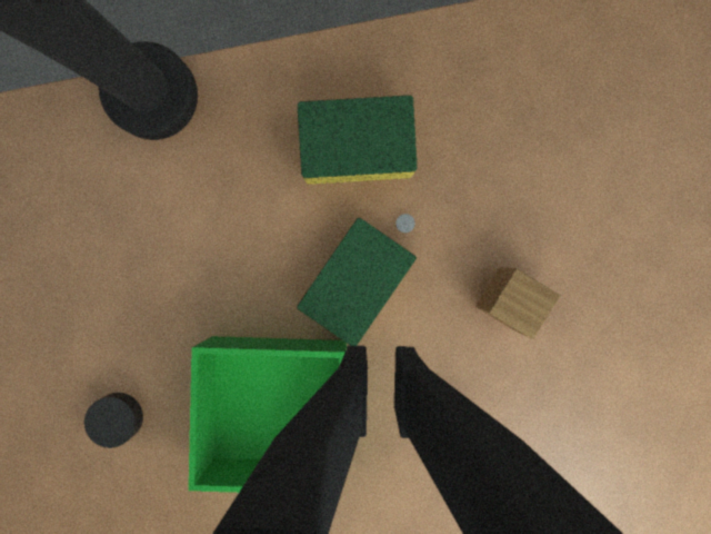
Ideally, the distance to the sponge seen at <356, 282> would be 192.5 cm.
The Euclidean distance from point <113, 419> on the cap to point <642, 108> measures 61 cm.
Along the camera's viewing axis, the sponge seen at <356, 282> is 41.9 cm out.
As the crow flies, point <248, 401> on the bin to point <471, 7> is 45.4 cm.
